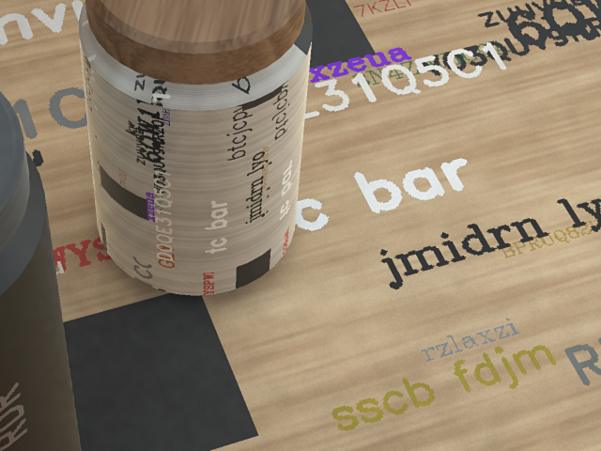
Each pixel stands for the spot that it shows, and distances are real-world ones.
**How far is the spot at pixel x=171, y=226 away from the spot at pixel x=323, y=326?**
6 centimeters

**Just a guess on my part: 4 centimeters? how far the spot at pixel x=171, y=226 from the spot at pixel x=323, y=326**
6 centimeters

